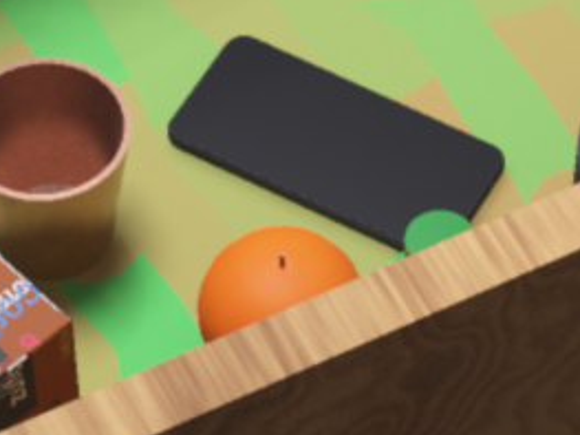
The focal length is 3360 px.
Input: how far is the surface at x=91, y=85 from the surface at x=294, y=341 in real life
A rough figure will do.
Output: approx. 60 centimetres
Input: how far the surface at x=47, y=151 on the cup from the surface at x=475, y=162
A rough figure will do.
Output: approx. 20 centimetres
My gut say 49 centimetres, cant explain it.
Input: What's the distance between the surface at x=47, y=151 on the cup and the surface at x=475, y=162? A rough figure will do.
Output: approx. 20 centimetres
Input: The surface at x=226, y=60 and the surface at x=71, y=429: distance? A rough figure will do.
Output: approx. 71 centimetres
